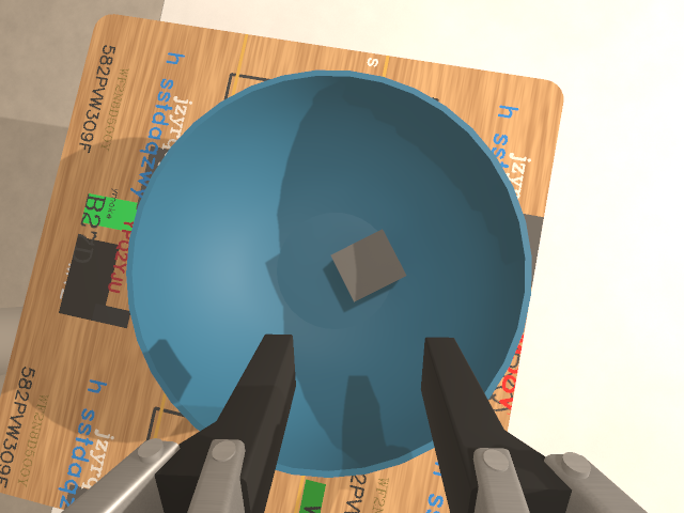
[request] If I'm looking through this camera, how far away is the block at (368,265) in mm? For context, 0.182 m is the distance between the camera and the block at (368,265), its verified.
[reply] 182 millimetres
